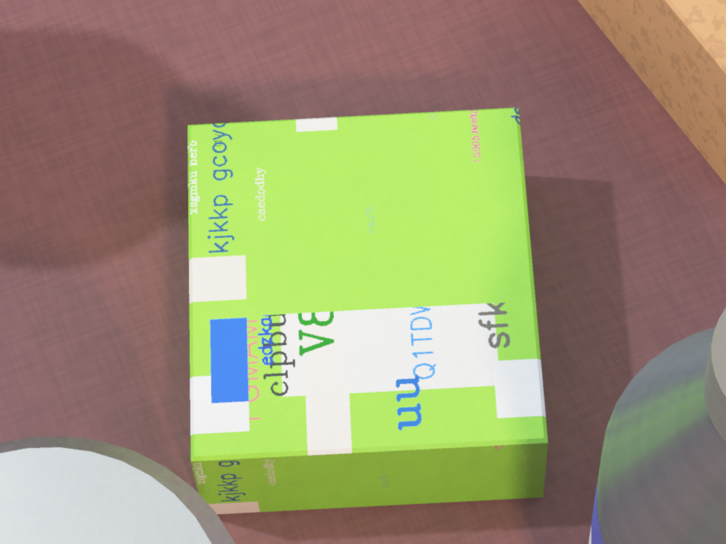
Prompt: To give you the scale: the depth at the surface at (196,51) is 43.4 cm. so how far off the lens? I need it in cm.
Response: 43.4 cm

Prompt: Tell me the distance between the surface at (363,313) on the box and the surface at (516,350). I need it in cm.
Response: 2.5 cm

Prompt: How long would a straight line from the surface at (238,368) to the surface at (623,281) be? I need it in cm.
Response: 7.2 cm

